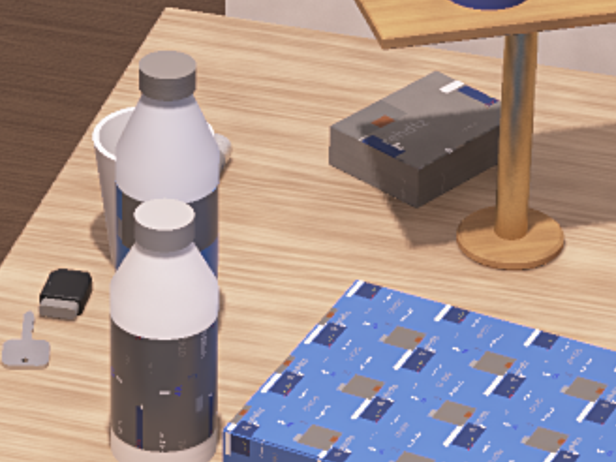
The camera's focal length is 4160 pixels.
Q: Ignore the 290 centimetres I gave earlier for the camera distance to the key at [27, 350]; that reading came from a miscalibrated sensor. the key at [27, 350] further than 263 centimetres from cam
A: no
